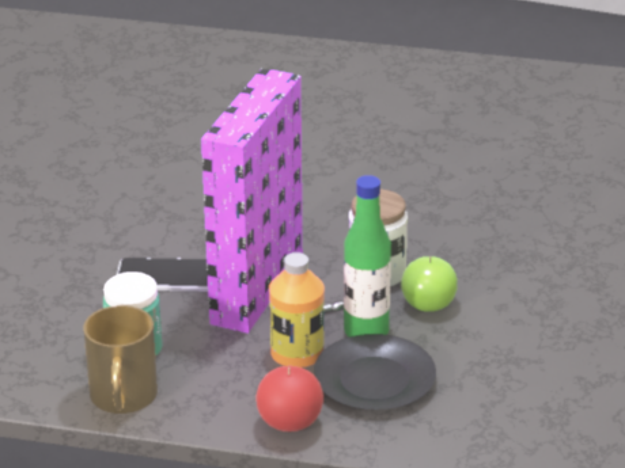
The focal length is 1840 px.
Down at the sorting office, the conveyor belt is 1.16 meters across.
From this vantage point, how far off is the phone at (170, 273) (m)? roughly 2.54 meters
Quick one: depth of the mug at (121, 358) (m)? roughly 2.25 meters
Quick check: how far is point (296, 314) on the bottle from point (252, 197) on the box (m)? roughly 0.16 meters
